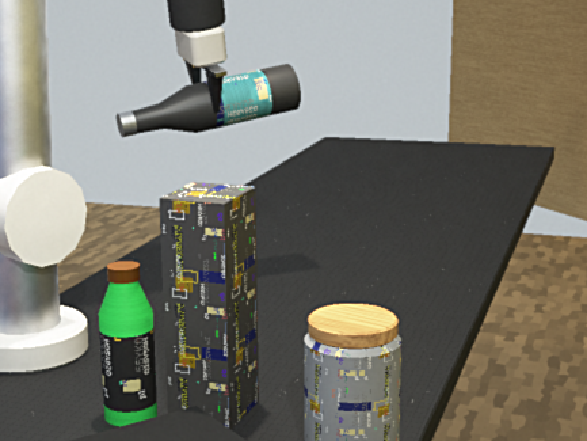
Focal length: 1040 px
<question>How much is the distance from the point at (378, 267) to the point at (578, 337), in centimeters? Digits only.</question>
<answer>254.4</answer>
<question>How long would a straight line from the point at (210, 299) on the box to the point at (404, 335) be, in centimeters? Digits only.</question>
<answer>34.4</answer>
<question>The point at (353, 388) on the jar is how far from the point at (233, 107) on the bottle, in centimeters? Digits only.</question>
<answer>53.3</answer>
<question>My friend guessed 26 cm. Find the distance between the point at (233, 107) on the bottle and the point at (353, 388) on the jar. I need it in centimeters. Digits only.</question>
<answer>53.3</answer>
